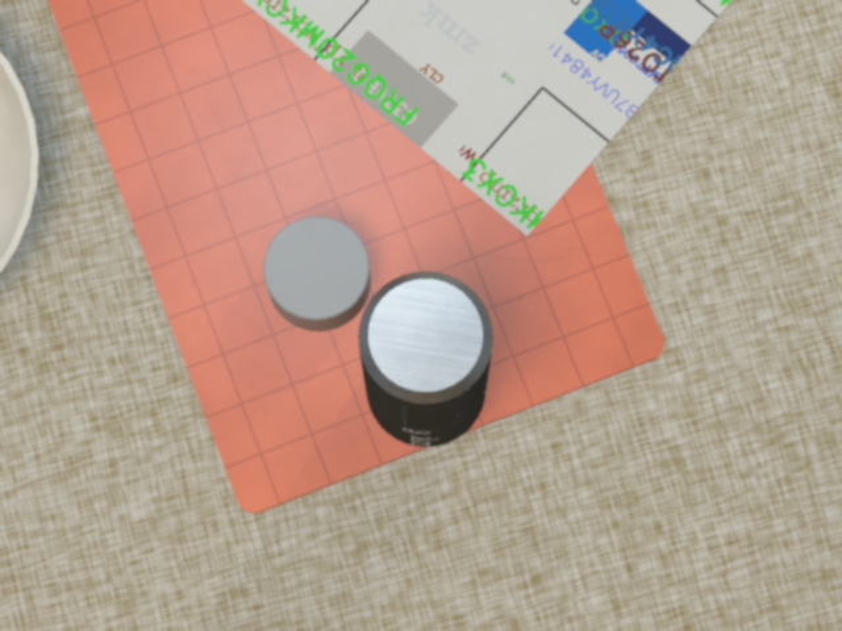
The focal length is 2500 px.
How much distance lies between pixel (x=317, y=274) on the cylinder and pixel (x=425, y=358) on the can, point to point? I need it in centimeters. 12.8 centimetres.
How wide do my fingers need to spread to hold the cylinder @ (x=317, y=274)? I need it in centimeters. 4.5 centimetres.
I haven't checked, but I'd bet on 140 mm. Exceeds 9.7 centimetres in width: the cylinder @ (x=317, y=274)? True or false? False.
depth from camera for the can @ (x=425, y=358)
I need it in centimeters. 97.8 centimetres.
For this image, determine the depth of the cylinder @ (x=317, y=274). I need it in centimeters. 109.2 centimetres.
